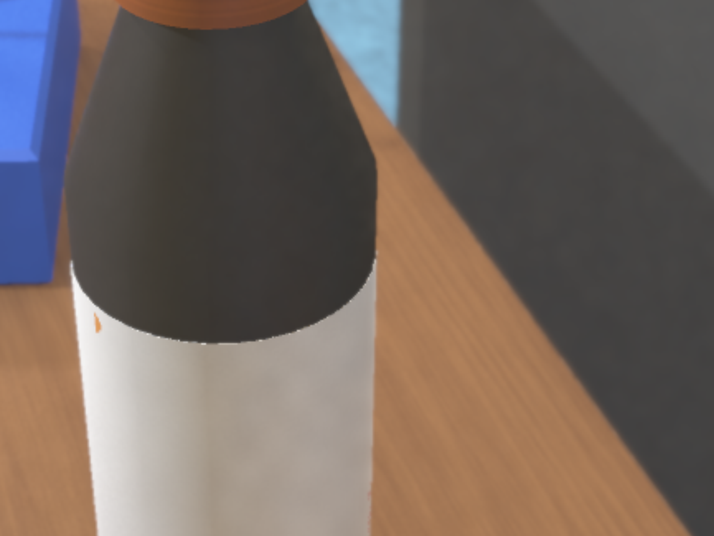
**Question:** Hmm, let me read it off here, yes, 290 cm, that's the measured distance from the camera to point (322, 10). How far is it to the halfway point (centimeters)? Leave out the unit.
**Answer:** 145

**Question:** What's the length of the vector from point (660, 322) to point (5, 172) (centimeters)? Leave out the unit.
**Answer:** 43.1

